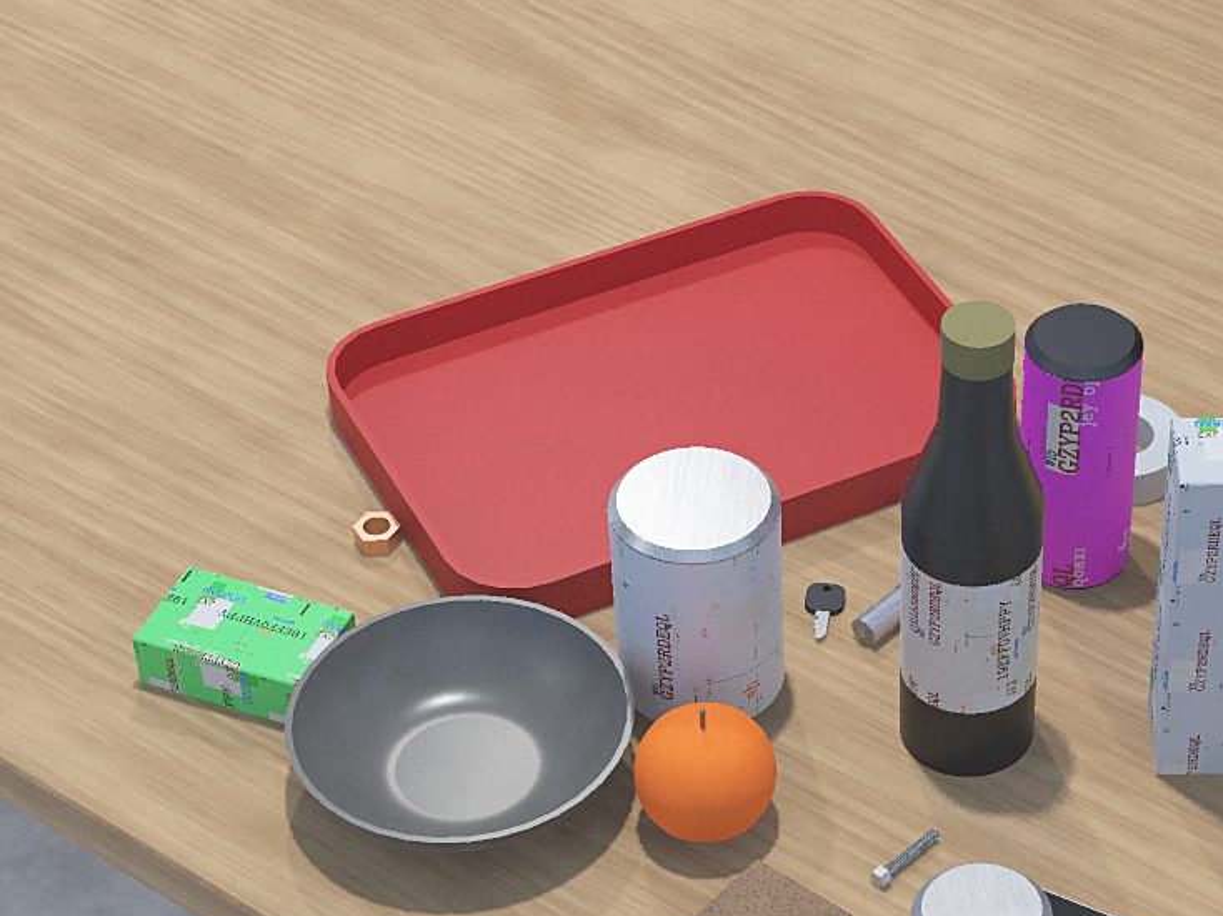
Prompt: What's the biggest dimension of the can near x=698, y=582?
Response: 11 centimetres

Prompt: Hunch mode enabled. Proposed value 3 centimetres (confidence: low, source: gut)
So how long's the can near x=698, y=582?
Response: 11 centimetres

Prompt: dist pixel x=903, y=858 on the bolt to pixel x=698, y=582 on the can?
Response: 15 centimetres

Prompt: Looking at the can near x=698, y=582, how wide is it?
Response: 7 centimetres

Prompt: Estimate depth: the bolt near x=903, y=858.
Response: 146 centimetres

